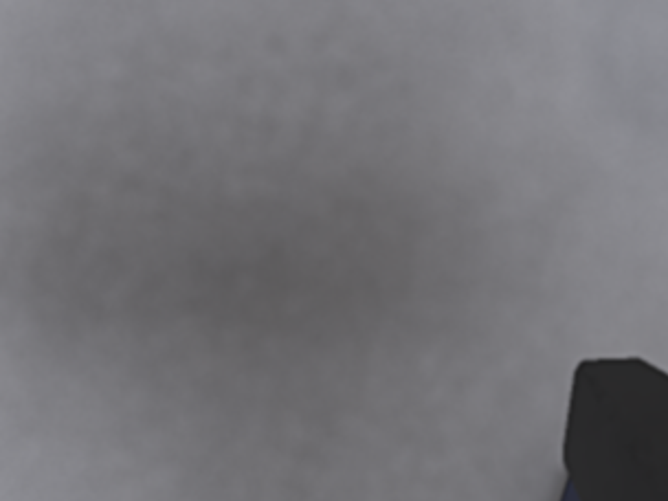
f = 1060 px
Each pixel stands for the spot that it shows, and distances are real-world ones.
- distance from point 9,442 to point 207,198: 68 mm
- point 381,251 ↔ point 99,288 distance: 68 mm
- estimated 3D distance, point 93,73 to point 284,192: 51 mm
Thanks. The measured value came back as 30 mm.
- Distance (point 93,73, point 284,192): 30 mm
